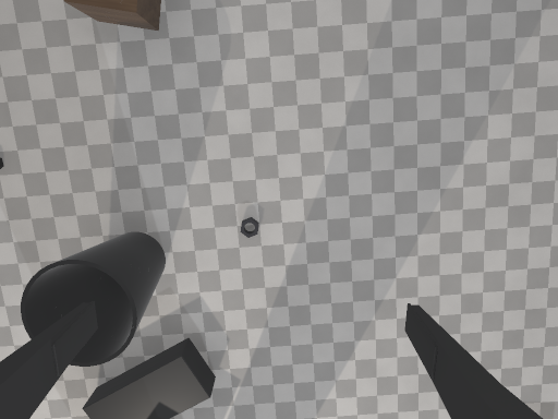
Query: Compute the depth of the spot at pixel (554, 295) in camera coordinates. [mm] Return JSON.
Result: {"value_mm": 377}
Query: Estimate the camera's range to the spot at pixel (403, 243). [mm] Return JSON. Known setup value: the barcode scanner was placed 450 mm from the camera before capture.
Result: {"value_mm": 364}
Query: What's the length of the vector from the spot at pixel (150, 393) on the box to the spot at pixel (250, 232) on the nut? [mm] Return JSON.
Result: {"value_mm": 179}
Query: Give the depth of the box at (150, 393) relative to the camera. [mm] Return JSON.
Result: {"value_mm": 362}
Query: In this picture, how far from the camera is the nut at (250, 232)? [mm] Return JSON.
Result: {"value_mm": 355}
